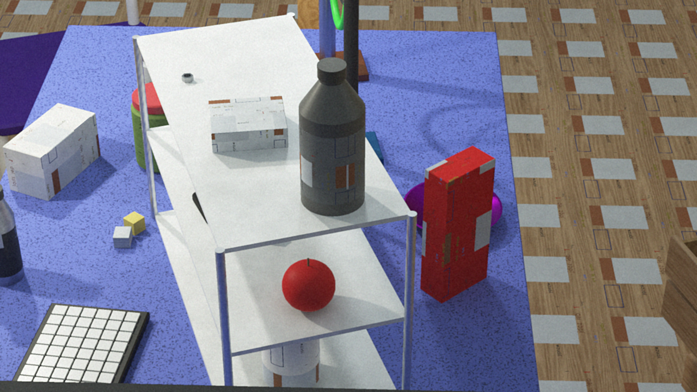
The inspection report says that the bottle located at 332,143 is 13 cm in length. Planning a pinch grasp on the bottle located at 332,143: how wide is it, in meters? The physical width of the bottle located at 332,143 comes out to 0.05m.
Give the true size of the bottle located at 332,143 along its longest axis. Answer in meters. The span of the bottle located at 332,143 along its longest direction is 0.13m.
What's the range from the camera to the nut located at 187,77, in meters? In camera coordinates, the nut located at 187,77 has a depth of 1.24m.
